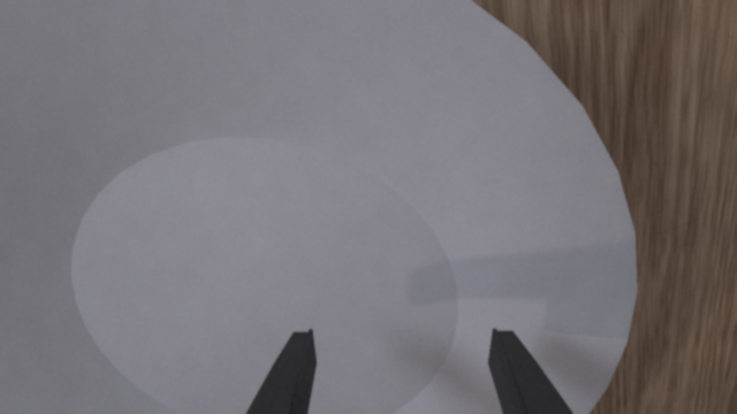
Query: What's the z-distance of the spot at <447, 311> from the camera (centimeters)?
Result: 15.8
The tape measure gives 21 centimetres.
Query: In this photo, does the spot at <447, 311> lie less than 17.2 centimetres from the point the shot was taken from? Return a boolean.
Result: False
